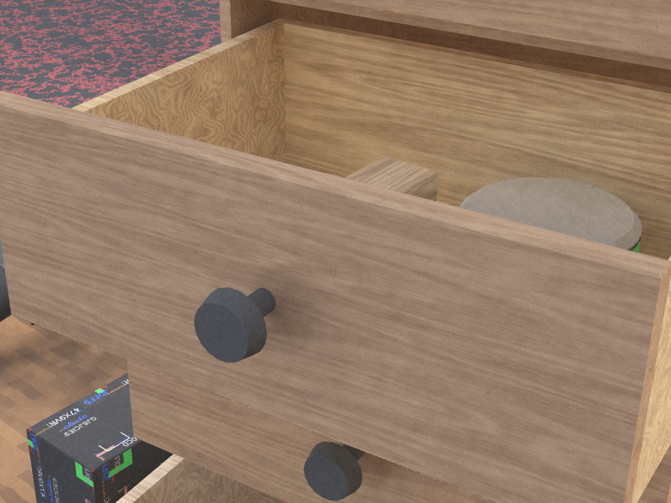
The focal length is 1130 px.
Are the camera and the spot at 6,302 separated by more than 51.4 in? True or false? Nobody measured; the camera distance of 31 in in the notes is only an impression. false
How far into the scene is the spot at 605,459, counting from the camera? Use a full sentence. Relative to the camera, the spot at 605,459 sits at a depth of 14.6 in.
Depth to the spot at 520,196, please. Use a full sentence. The spot at 520,196 is at a depth of 21.5 in.
